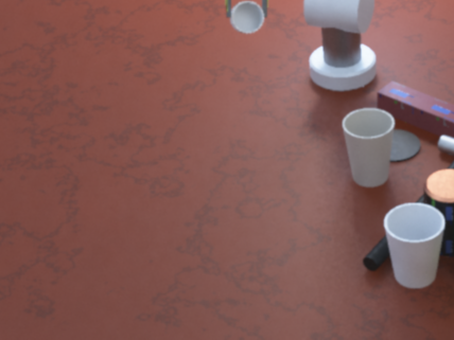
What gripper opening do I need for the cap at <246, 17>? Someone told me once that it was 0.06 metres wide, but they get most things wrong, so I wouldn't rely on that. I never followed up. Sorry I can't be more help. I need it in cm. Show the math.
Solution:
Distance: about 172.3 cm
Edge pixels: (230, 17), (263, 17)
Span in the image = 263 - 230 = 33 px
Focal length: about 1200 px
True span = distance * span in the image / focal length = 172.3 * 33 / 1200 = 4.7 cm
